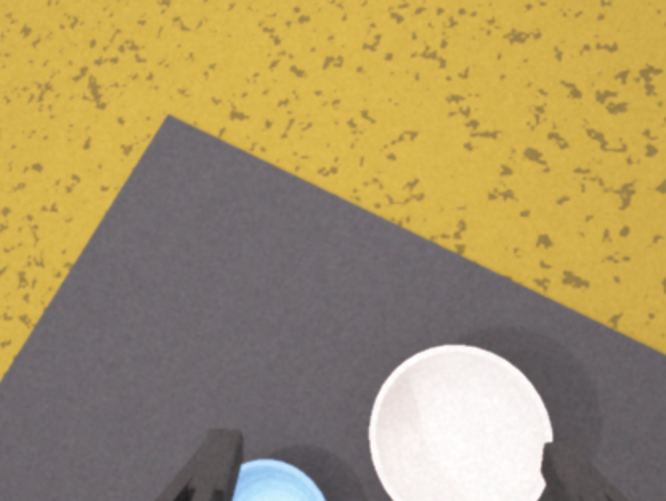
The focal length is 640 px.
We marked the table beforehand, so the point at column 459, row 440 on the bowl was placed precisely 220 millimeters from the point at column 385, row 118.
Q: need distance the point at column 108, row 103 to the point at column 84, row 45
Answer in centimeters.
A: roughly 6.9cm
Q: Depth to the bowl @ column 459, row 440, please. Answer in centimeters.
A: roughly 38.1cm
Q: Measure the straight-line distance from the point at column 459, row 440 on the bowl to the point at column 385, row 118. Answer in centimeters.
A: 22cm
